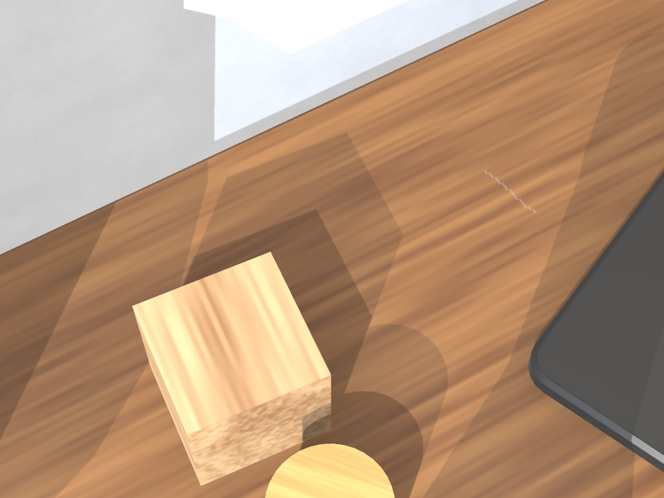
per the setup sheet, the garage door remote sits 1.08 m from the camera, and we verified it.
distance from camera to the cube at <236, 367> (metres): 0.34
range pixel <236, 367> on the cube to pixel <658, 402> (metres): 0.12
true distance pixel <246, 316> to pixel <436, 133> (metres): 0.11
